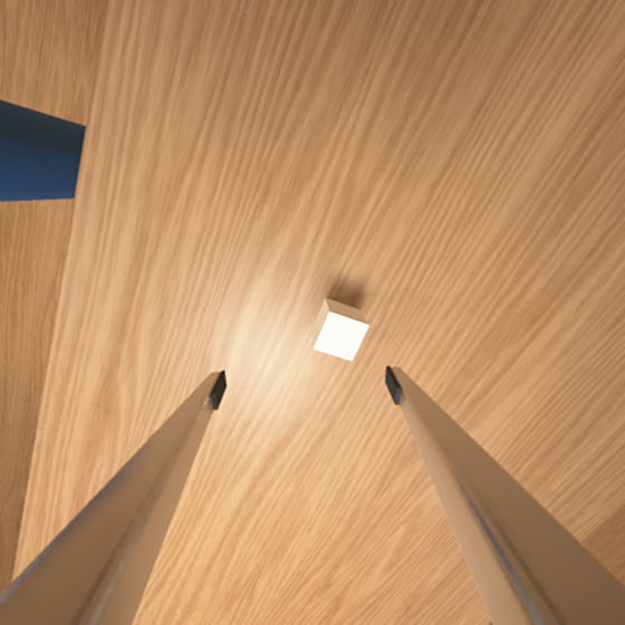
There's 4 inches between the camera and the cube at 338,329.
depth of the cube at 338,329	4 inches
